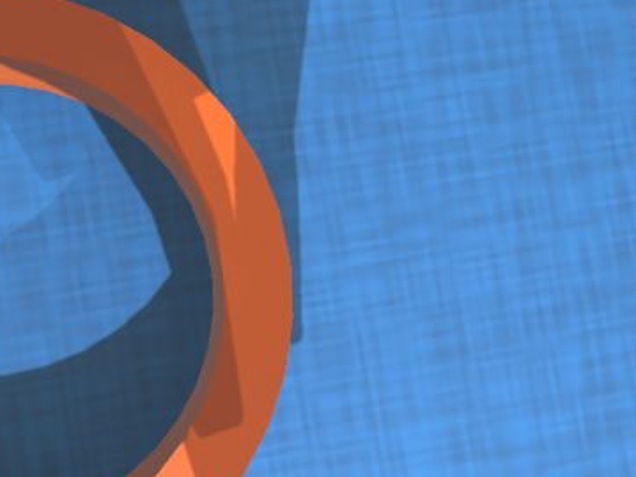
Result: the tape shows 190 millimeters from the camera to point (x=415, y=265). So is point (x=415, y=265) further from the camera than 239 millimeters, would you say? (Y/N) N.
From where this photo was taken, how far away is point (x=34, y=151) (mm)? 179
